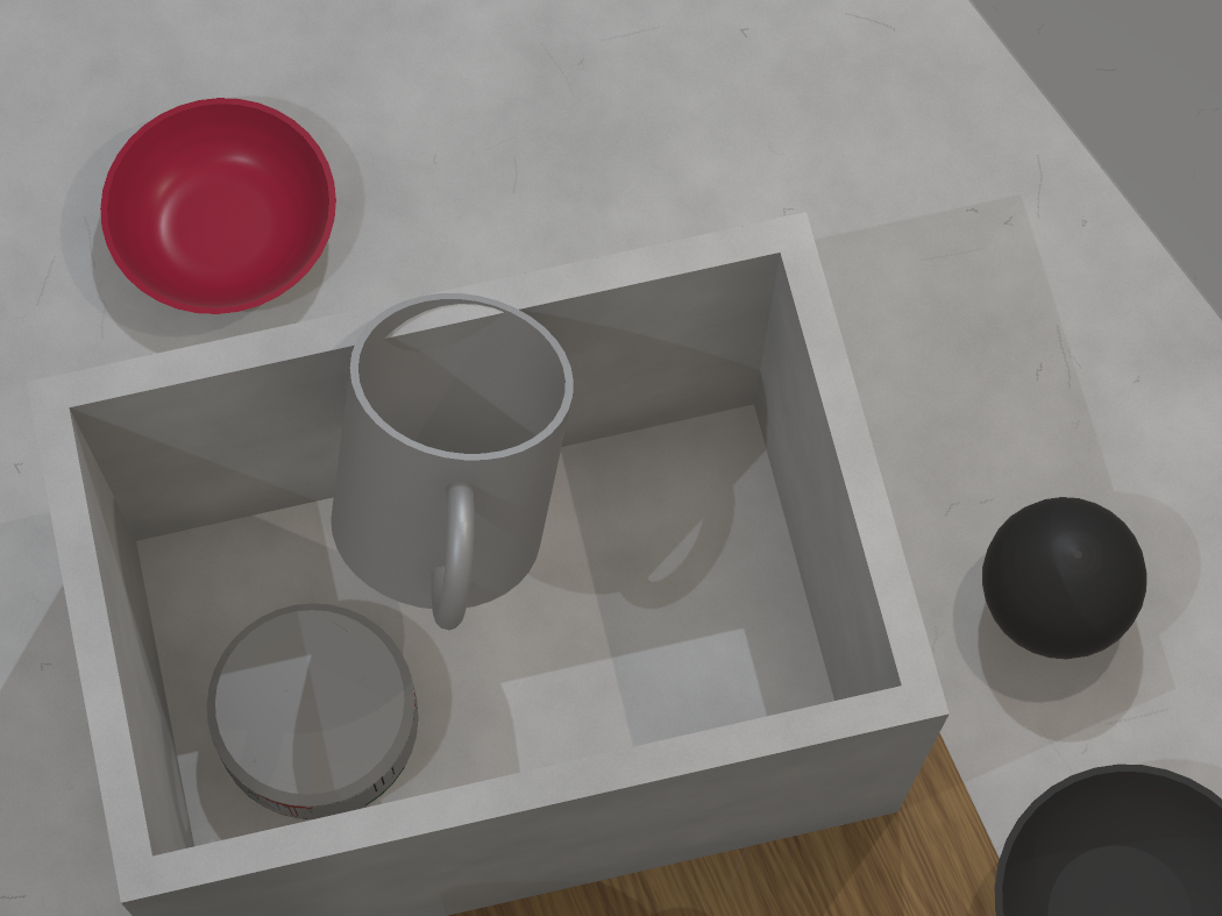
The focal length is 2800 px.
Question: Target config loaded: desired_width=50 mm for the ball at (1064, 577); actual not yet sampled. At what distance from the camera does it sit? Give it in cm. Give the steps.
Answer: True size: about 6.5 cm
Edges: (982, 577), (1145, 577)
Size in pixels = 1145 - 982 = 163 px
Distance = focal length * true size / size in pixels = 2800 * 6.5 / 163 = 111.7 cm
